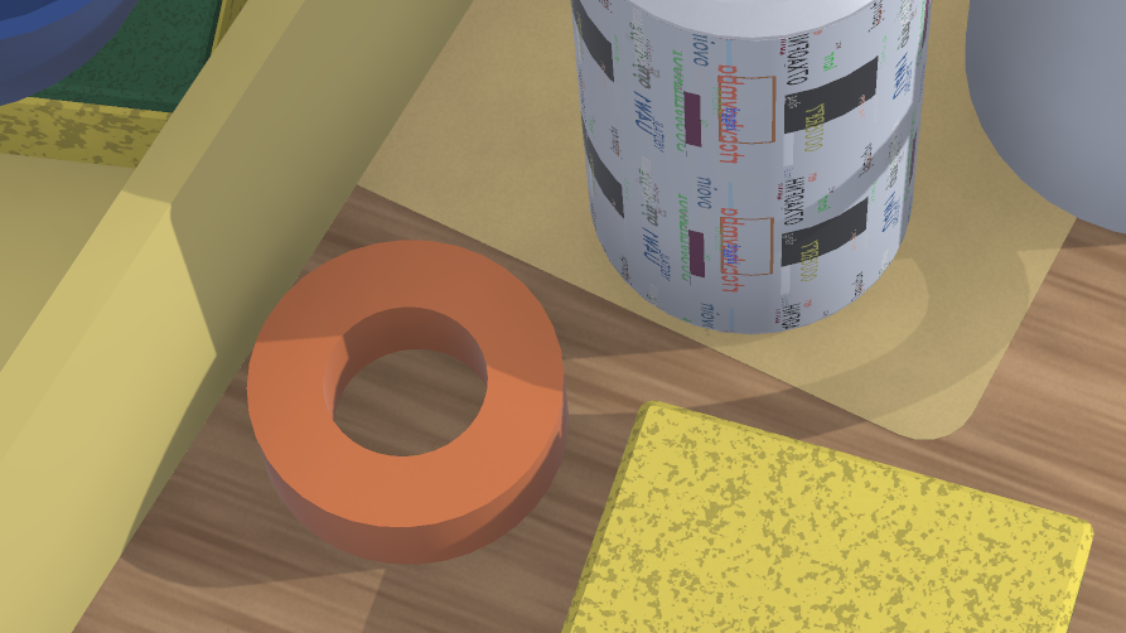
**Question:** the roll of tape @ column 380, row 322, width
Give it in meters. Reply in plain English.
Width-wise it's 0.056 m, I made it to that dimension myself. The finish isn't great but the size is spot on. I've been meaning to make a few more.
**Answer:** 0.056 m wide.

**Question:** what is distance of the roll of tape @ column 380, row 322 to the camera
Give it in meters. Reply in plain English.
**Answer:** 0.6 m.

